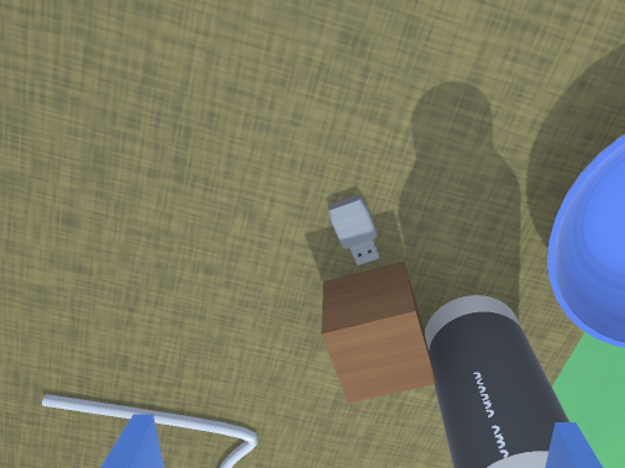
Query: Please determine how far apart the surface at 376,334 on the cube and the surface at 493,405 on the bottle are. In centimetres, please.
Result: ~5.7 centimeters
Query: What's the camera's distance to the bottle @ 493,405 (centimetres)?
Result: ~21.5 centimeters
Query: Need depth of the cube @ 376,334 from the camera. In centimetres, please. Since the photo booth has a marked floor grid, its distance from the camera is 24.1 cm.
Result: 24.1 centimeters
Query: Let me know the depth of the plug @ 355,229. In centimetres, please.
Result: ~25.8 centimeters
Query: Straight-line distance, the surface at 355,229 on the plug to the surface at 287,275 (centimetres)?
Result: ~4.8 centimeters
